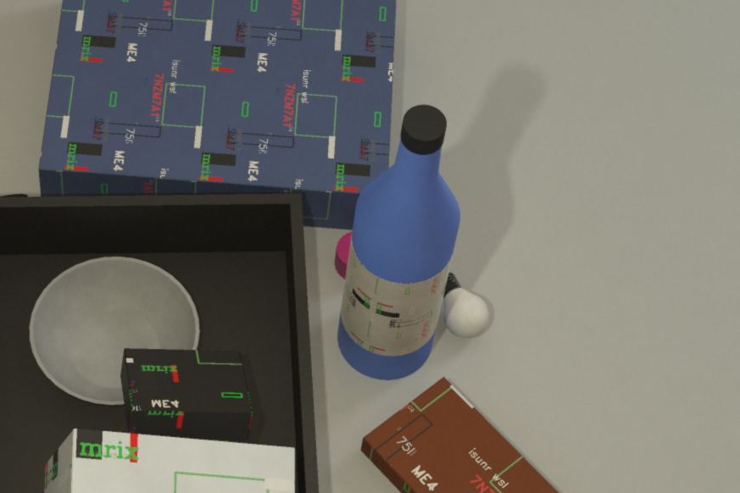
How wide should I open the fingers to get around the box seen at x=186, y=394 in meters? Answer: 0.09
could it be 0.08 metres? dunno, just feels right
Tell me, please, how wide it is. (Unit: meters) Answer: 0.09
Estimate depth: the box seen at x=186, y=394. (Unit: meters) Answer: 1.59
